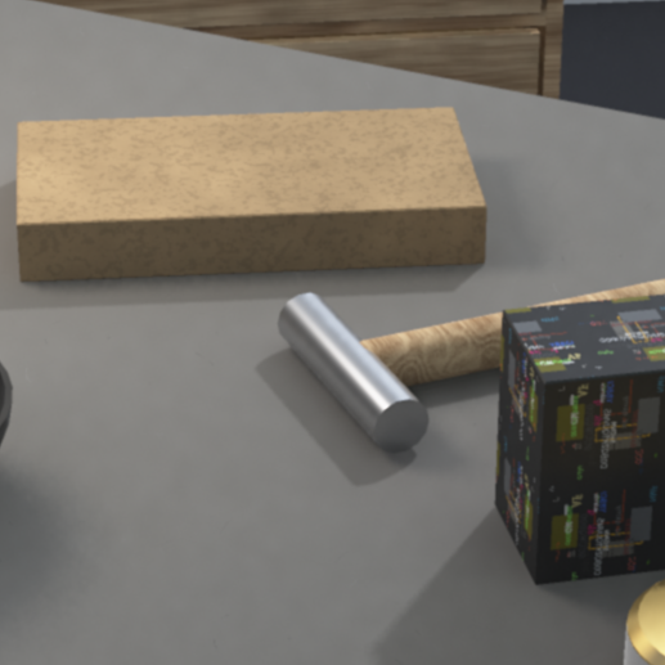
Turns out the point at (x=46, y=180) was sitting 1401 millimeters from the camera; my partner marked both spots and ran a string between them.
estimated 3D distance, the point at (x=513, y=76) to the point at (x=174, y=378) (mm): 1408
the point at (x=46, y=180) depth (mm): 1401
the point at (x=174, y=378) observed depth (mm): 1288
